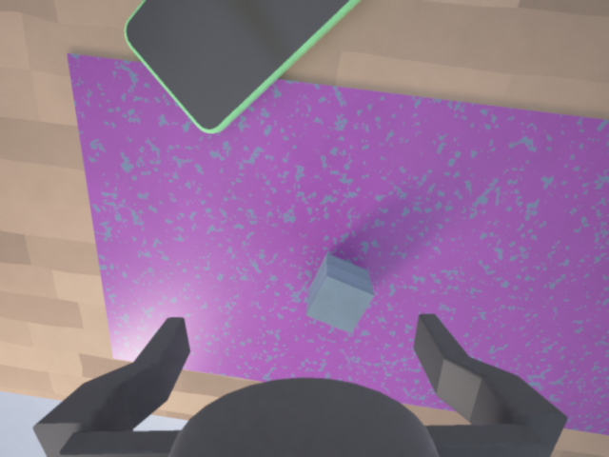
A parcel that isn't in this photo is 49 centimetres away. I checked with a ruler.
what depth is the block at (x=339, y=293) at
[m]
0.168 metres
